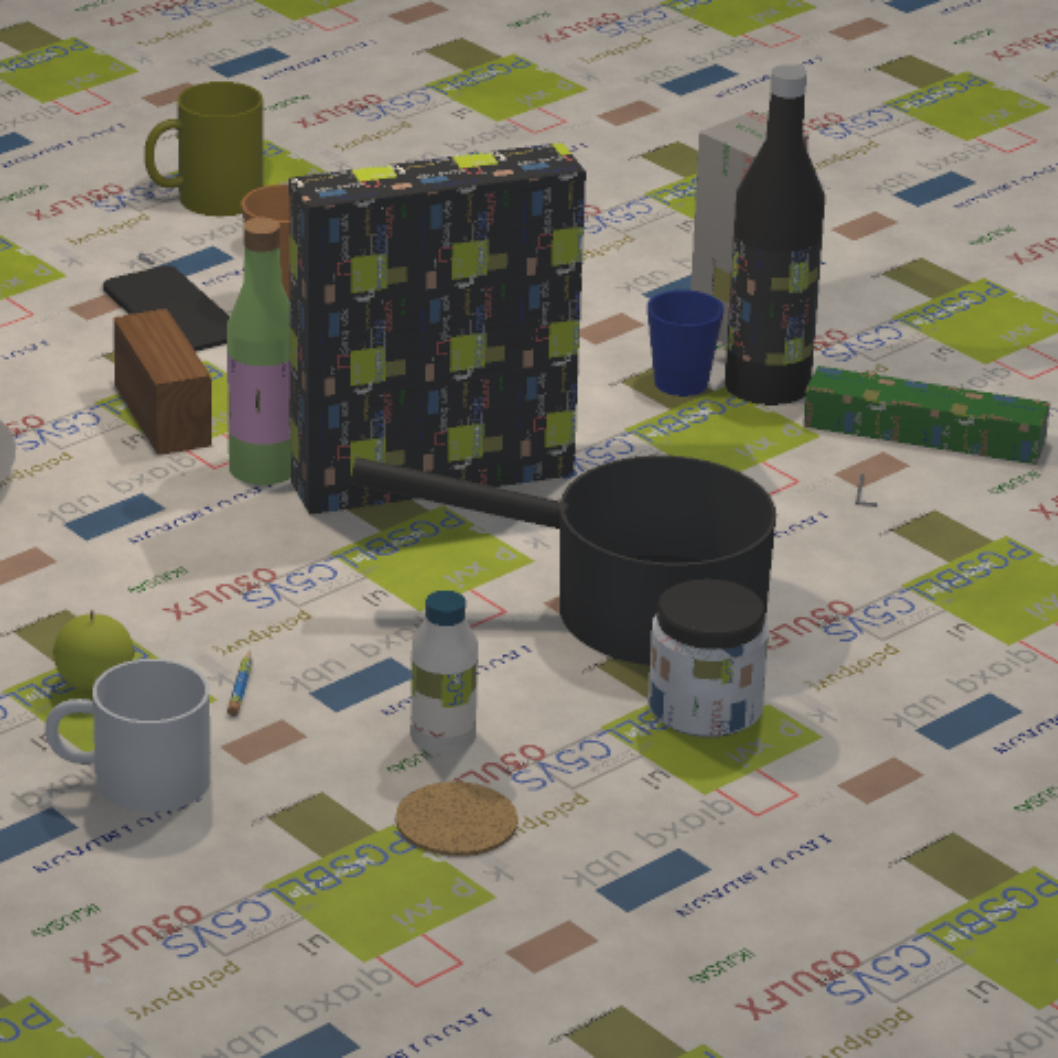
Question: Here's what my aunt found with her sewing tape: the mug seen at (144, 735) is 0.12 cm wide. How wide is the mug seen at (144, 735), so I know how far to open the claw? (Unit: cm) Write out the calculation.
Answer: 0.12 cm can't be right, so I'll go by the picture.
Depth ≈ 288.2 cm
Edge pixels: (47, 735), (208, 735)
Size in pixels = 208 - 47 = 161 px
Focal length ≈ 3870 px
Physical size = depth · size in pixels / focal length = 288.2 · 161 / 3870 = 12.0 cm
